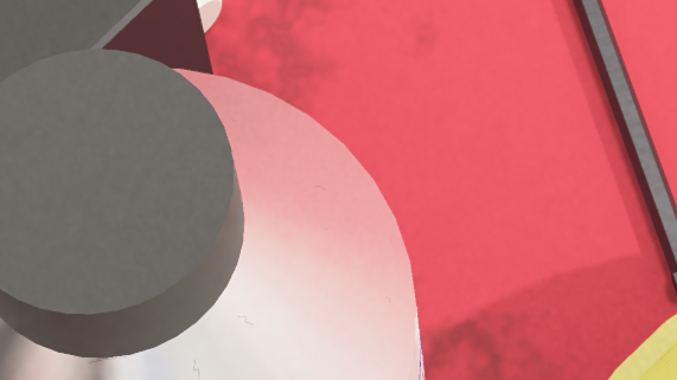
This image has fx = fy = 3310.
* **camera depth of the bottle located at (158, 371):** 35.3 cm.
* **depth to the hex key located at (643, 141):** 48.4 cm.
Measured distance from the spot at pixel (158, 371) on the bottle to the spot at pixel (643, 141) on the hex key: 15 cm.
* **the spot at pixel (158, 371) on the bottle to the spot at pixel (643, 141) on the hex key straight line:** 15 cm.
